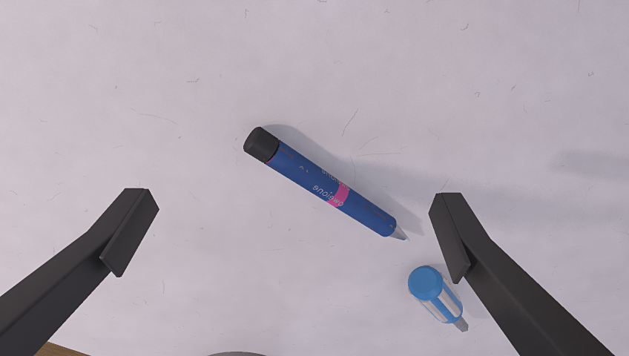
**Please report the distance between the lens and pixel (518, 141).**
139 mm

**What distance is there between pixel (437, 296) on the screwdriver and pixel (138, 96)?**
202 mm

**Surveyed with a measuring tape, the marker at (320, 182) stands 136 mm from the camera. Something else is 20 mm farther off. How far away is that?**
156 mm

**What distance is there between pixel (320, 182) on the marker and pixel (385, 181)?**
39 mm

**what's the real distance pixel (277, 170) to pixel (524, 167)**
128 mm

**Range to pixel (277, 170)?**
130 mm

